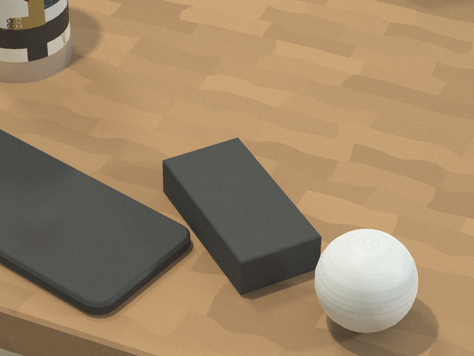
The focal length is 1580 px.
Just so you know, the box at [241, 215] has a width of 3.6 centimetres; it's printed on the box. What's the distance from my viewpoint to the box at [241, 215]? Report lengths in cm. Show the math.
Real size: about 3.6 cm (as stated)
Opposite edges: (202, 242), (278, 185)
Size in pixels = sqrt((278 - 202)^2 + (242 - 185)^2) = 95 px
Depth = focal length * real size / size in pixels = 1580 * 3.6 / 95 = 59.9 cm
